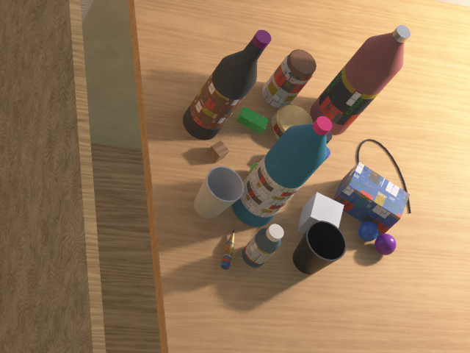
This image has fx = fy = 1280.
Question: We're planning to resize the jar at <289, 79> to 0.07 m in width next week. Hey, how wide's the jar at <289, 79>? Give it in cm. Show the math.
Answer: Depth ≈ 256.3 cm
Edges: (276, 69), (302, 88)
Size in the image = √((302 - 276)² + (88 - 69)²) = 32 px
True size = depth · size in the image / focal length = 256.3 · 32 / 1280 = 6.4 cm
